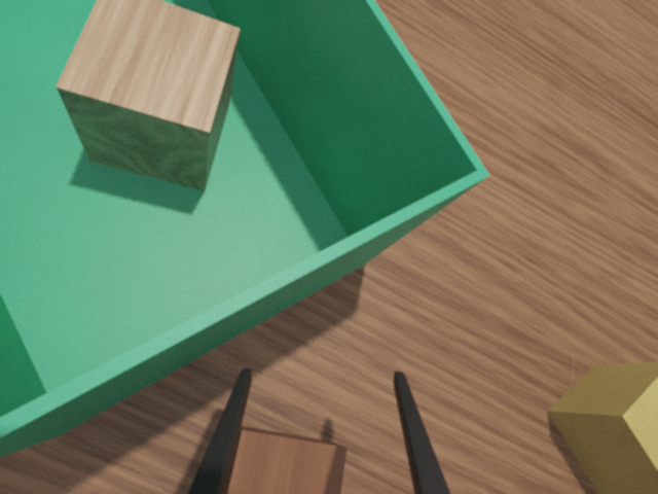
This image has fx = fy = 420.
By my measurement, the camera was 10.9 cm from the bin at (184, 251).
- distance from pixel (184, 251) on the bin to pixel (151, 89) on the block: 4 cm.
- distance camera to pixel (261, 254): 11.5 cm.
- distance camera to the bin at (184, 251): 10.9 cm.
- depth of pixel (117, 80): 8.6 cm.
